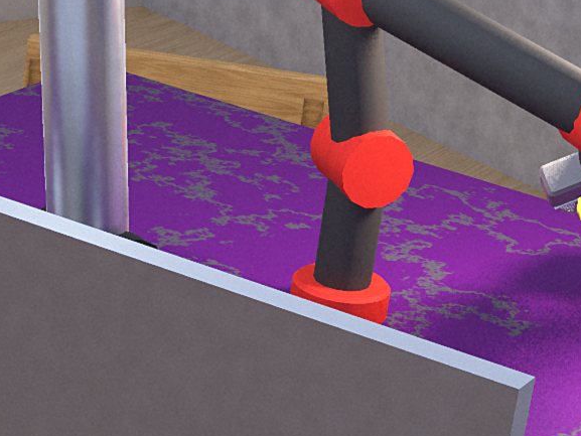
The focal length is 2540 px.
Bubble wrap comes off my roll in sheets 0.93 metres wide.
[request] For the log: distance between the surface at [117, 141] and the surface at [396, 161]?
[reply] Approx. 0.4 metres.
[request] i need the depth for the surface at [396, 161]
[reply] Approx. 2.42 metres.
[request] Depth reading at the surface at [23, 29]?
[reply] Approx. 6.4 metres.
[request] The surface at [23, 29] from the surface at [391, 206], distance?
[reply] Approx. 3.7 metres.
